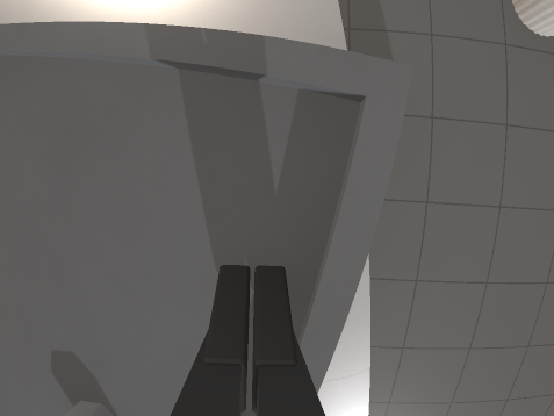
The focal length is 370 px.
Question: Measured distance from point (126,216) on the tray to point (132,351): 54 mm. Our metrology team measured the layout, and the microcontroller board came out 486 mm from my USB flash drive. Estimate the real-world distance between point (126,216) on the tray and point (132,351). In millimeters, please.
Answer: 54 mm, going by the figure you gave.

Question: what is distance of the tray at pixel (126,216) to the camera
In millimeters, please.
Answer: 115 mm from the camera.

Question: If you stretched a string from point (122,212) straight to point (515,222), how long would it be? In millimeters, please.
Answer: Straight line: 128 mm.

